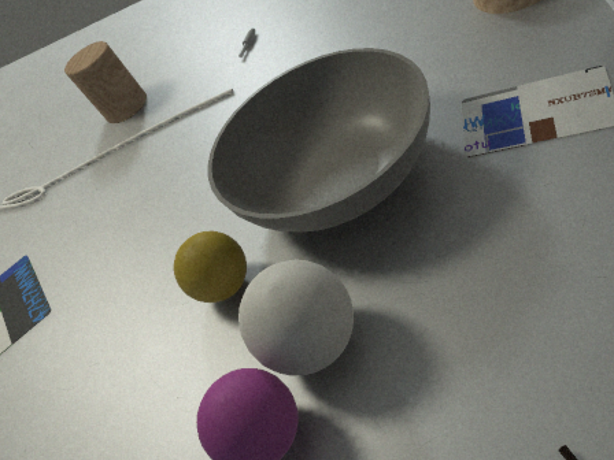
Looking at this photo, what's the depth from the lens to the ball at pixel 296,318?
Looks like 25.8 cm.
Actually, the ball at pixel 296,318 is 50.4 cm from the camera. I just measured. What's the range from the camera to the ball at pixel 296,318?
The camera is 50.4 cm from the ball at pixel 296,318.
